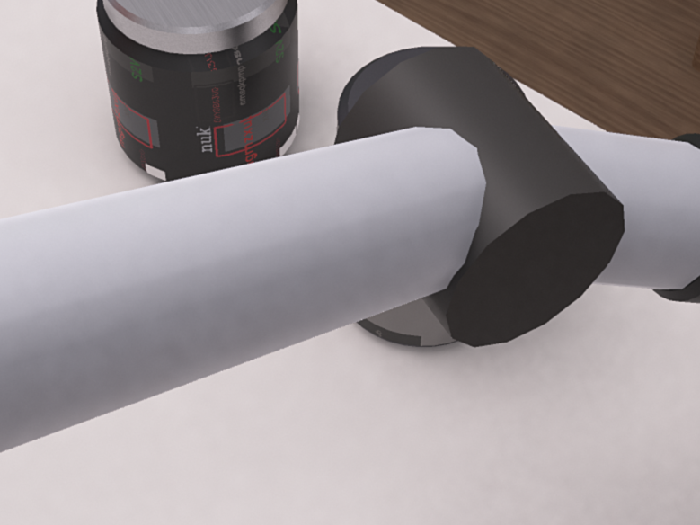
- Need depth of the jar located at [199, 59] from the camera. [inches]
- 24 in from the camera.
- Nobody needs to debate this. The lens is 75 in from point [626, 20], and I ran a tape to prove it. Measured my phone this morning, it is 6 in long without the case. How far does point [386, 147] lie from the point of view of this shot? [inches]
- That's 15 in.
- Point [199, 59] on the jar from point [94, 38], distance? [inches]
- 6 in
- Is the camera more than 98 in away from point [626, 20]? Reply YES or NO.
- NO
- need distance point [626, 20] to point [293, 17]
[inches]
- It comes to 52 in.
